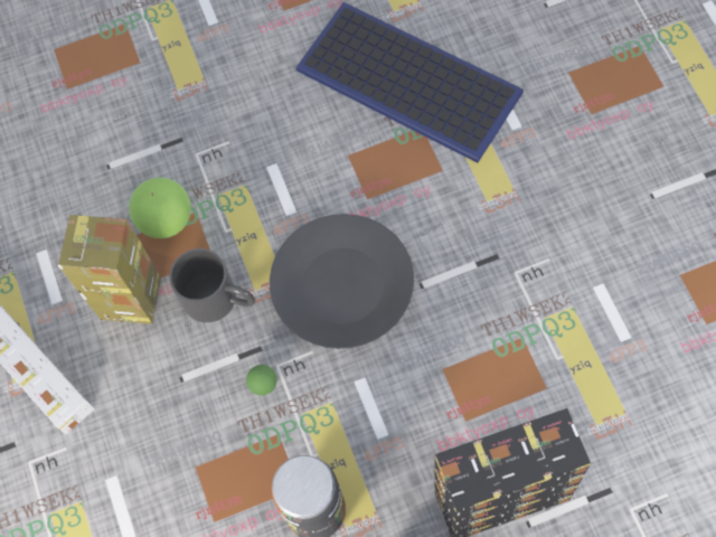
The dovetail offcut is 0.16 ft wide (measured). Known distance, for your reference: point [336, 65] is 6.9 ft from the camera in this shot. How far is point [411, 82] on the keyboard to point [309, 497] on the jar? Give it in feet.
Approx. 2.7 ft.
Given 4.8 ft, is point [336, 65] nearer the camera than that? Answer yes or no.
No.
